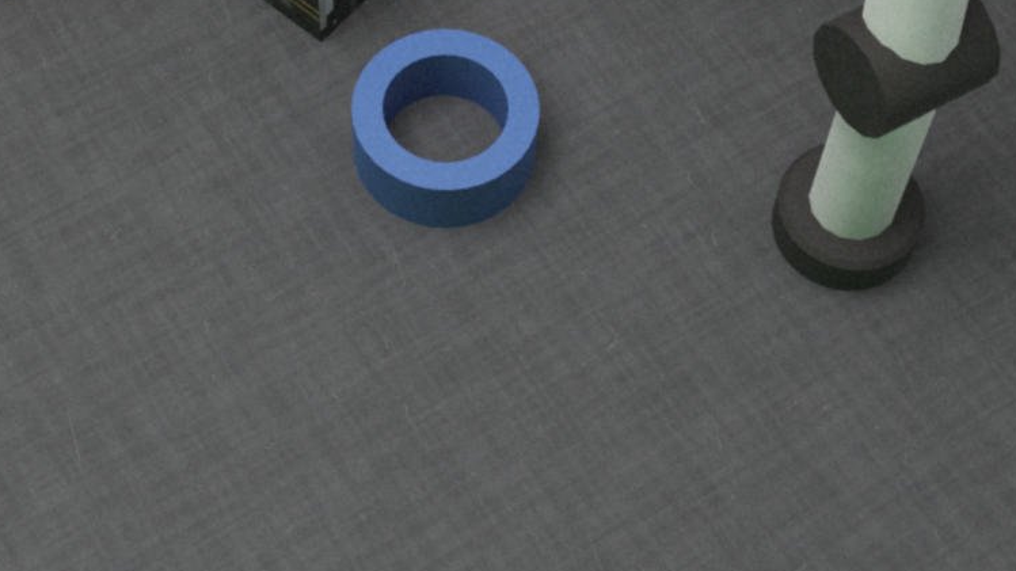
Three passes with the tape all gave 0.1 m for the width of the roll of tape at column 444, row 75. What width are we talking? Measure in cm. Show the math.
True size ≈ 10.0 cm (given)
There's nothing to calculate: the width is 10.0 cm.
